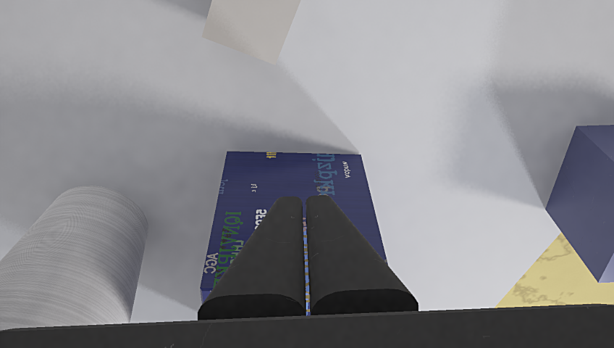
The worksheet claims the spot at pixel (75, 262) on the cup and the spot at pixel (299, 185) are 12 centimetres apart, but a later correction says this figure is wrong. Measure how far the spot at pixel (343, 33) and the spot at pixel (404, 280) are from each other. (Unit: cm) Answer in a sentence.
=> I'd say 17.1 centimetres.
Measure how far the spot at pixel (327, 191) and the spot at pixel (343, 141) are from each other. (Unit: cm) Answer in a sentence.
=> I'd say 3.6 centimetres.
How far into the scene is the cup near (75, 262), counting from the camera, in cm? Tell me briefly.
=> 19.9 centimetres, roughly.
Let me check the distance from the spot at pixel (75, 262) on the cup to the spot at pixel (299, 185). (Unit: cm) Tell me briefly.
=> Around 10.4 centimetres, point to point.
